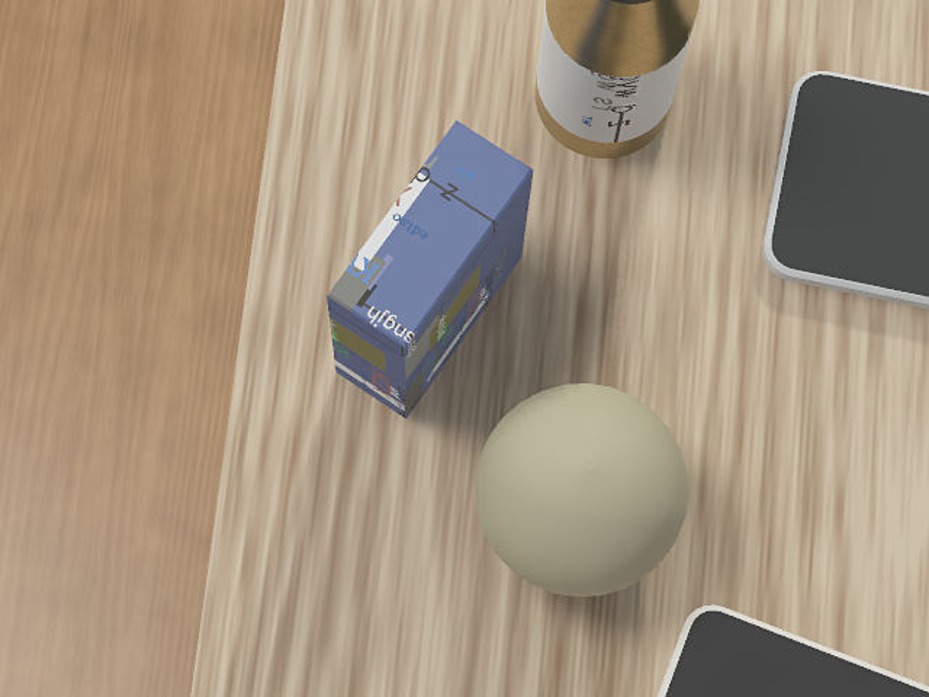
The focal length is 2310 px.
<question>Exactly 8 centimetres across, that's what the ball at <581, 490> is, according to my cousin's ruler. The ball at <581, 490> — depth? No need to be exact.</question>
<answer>The camera depth at the ball at <581, 490> is 84 centimetres.</answer>
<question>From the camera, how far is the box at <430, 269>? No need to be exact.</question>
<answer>The box at <430, 269> sits 84 centimetres from the camera.</answer>
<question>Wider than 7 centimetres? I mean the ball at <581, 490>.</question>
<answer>Yes</answer>
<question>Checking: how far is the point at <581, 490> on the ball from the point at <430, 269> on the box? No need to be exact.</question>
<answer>The Euclidean distance from the point at <581, 490> on the ball to the point at <430, 269> on the box measures 10 centimetres.</answer>
